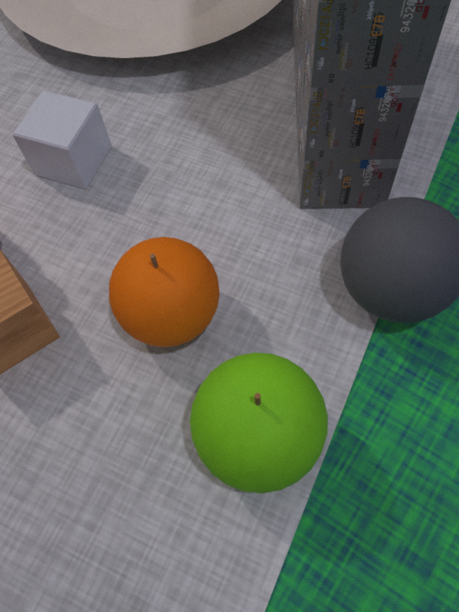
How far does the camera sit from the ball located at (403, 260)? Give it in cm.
27 cm from the camera.
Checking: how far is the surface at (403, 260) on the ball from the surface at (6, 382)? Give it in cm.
My estimate is 22.4 cm.
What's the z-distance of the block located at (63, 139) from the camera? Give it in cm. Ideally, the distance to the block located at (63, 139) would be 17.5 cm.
34.5 cm, roughly.
